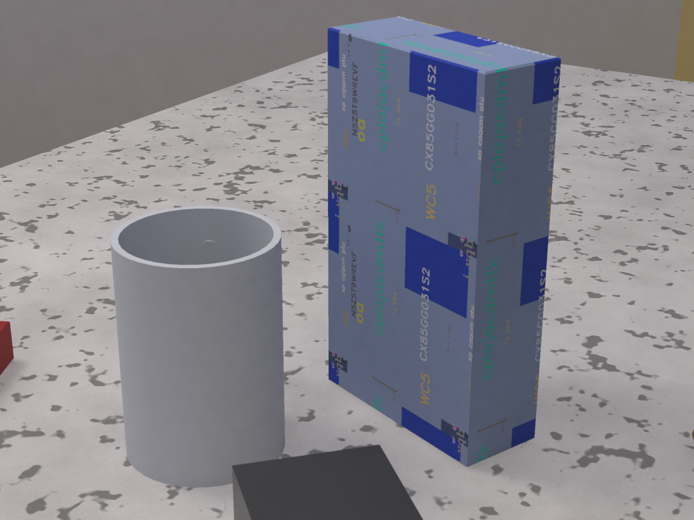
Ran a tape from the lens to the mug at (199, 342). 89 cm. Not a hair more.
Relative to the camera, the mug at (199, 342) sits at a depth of 89 cm.
